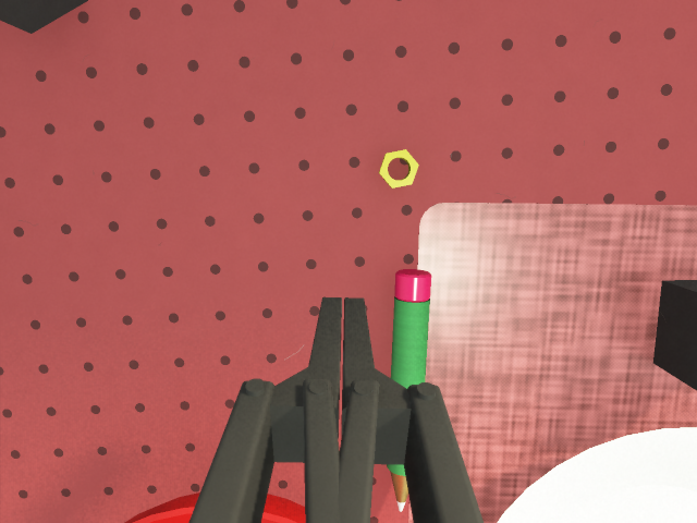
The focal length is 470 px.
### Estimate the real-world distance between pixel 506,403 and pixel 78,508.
241 mm.

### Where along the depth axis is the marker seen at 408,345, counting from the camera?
222 mm.

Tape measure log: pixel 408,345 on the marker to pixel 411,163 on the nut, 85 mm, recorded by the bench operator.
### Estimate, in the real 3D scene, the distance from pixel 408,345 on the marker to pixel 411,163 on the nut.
85 mm.

